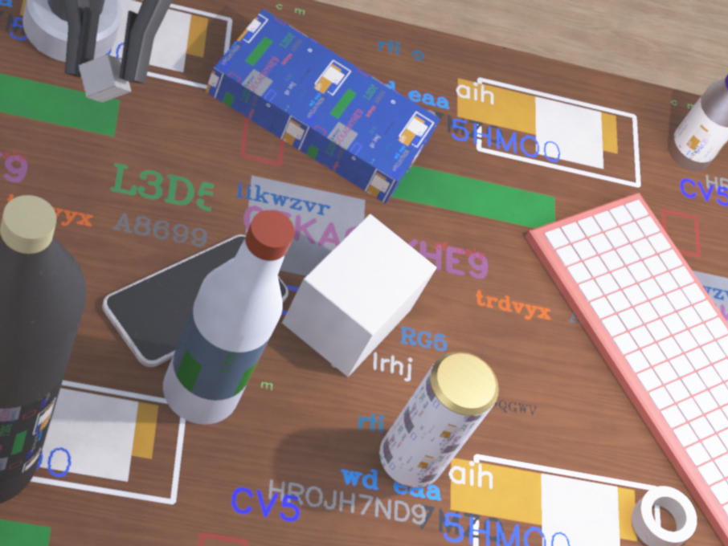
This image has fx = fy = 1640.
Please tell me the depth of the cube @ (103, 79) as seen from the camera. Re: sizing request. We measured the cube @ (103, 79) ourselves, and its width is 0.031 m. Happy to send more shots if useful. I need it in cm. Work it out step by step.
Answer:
Real size: about 3.1 cm (your figure)
Edges: (83, 85), (119, 73)
Size in pixels = sqrt((119 - 83)^2 + (85 - 73)^2) = 38 px
Distance from the camera = focal length * real size / size in pixels = 1640 * 3.1 / 38 = 133.8 cm
